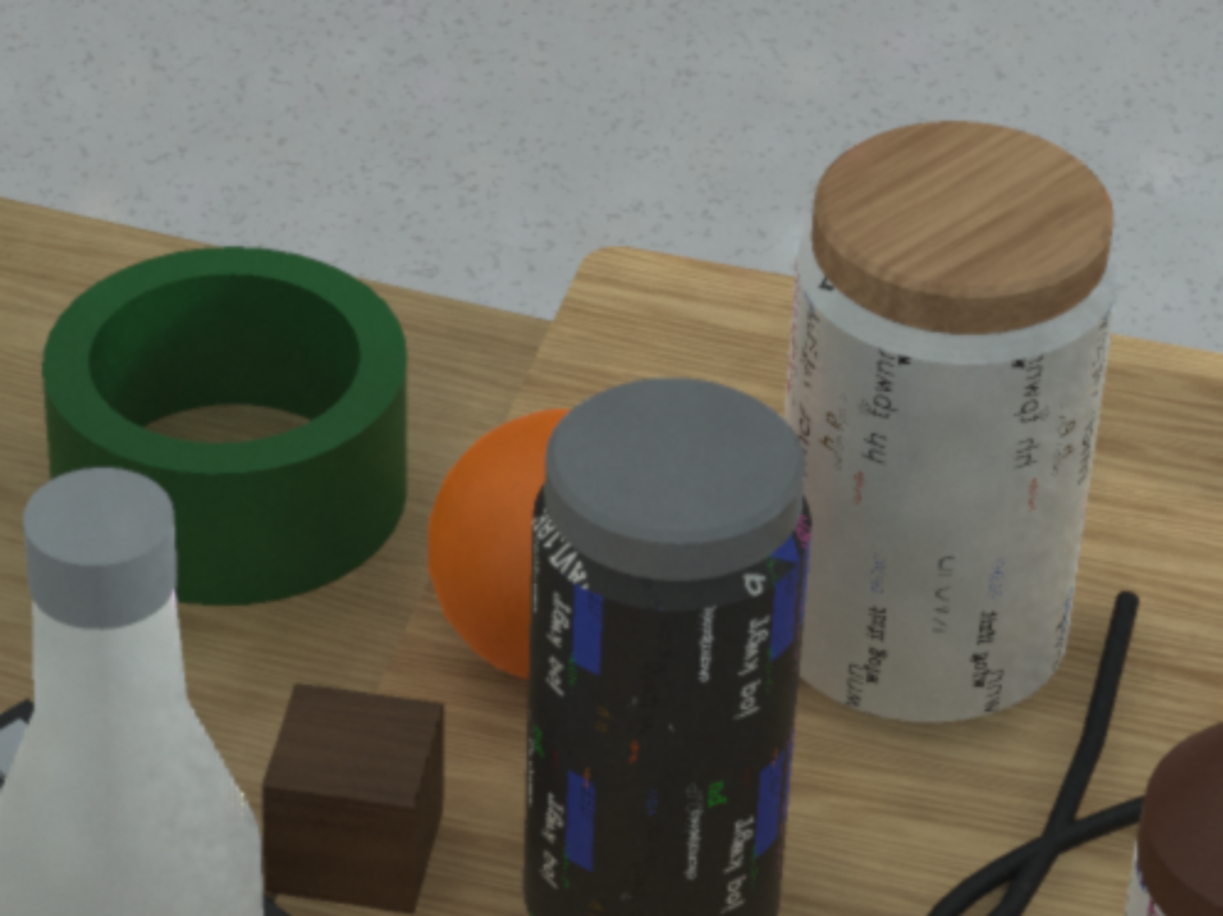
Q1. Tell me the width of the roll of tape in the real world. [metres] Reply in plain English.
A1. 0.099 m or so.

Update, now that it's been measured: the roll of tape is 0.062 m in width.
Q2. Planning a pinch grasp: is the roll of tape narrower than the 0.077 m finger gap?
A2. yes

